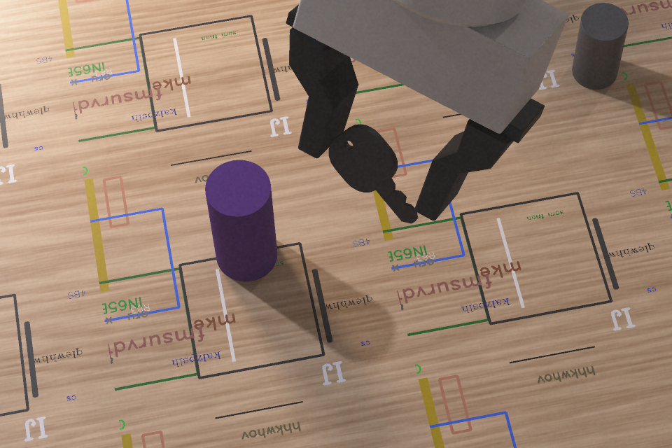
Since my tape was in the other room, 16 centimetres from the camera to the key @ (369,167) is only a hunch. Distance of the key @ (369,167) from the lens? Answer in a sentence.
Along the camera's viewing axis, the key @ (369,167) is 67 centimetres out.

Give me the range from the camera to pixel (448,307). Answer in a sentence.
Relative to the camera, pixel (448,307) sits at a depth of 101 centimetres.

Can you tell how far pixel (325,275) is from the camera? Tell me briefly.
The depth at pixel (325,275) is 102 centimetres.

